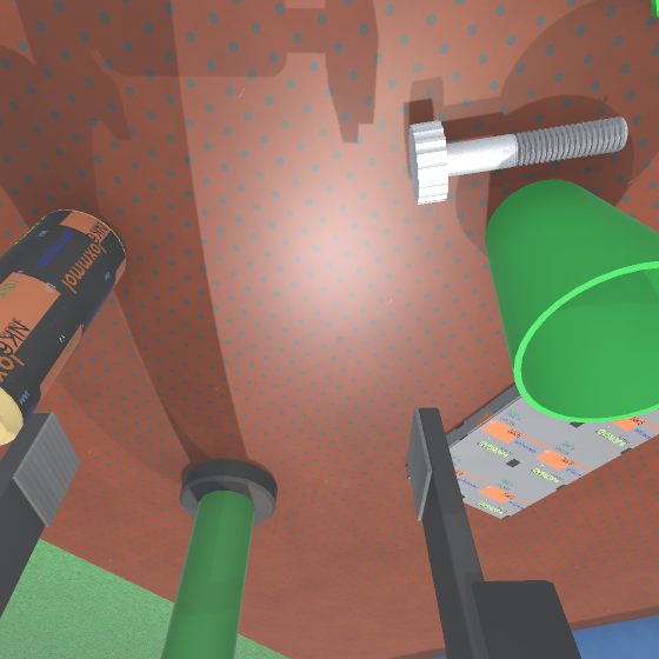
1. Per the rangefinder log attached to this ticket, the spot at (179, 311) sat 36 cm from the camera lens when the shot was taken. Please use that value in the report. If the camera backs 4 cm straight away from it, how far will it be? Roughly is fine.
40 cm
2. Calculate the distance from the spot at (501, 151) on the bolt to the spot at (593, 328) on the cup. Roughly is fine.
about 12 cm
